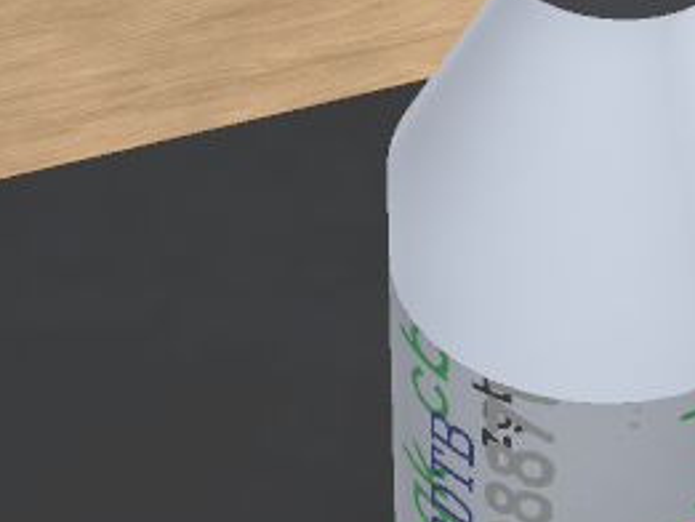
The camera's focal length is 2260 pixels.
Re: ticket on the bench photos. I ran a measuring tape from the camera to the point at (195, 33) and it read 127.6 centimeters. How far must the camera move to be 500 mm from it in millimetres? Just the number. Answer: 776
